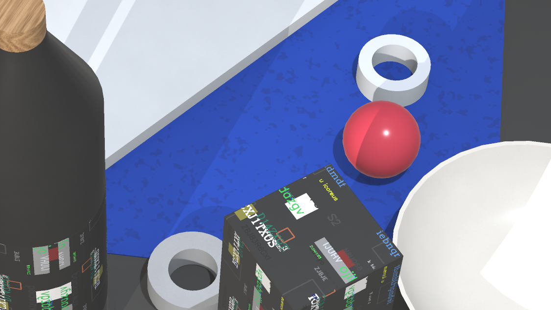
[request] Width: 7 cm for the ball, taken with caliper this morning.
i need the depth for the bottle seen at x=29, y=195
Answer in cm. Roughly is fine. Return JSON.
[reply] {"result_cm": 144}
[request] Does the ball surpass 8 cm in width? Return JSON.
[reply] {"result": false}
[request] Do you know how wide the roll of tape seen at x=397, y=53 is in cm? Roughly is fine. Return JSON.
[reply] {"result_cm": 7}
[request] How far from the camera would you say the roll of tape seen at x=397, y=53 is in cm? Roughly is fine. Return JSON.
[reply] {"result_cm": 186}
